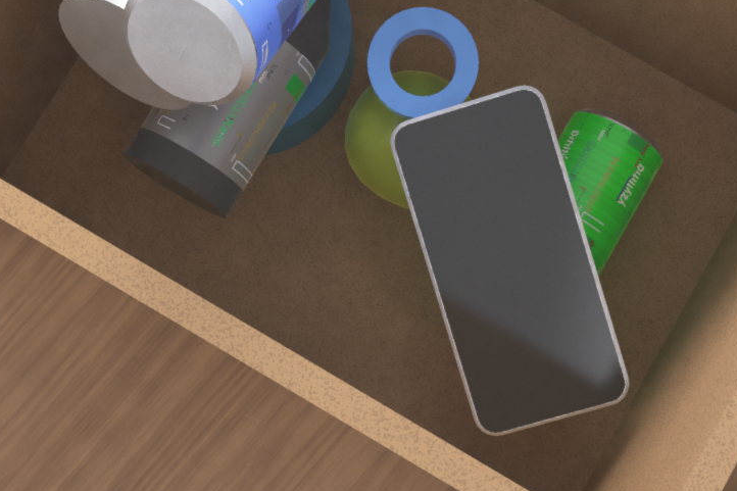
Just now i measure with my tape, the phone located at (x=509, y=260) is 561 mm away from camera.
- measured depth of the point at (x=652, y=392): 589 mm
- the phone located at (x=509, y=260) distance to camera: 561 mm
